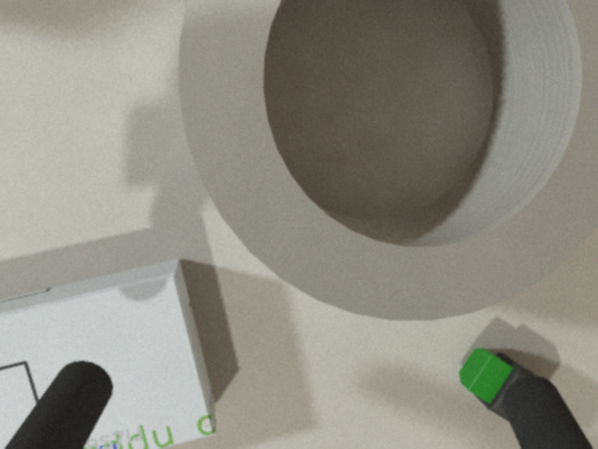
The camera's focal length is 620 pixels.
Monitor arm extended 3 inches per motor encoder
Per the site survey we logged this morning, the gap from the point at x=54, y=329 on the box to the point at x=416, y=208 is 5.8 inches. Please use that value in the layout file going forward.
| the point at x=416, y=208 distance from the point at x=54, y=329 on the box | 5.8 inches. |
